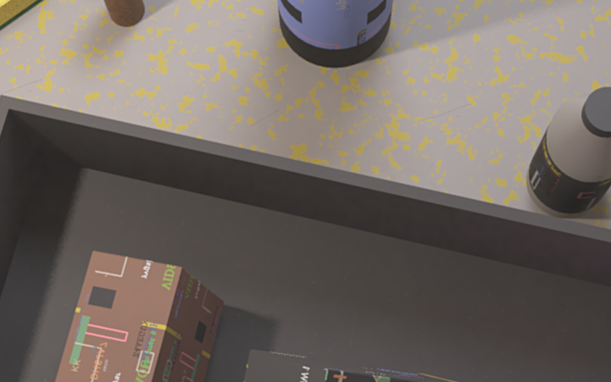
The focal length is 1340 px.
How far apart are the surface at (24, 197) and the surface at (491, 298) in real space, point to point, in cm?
35.3
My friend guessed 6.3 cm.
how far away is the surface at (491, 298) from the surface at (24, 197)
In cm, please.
35.3
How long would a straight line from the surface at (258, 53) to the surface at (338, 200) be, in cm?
16.9
